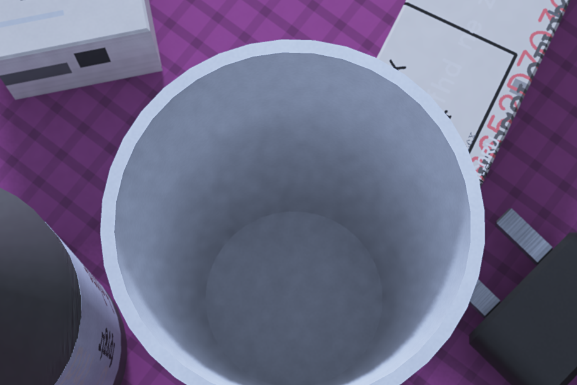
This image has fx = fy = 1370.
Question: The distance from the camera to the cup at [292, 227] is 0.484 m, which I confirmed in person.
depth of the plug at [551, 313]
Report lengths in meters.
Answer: 0.458

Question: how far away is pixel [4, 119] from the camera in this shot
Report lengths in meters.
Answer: 0.499

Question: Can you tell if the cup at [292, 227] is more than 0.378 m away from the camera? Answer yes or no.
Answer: yes

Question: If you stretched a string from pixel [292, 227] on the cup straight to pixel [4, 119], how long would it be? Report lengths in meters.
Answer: 0.113

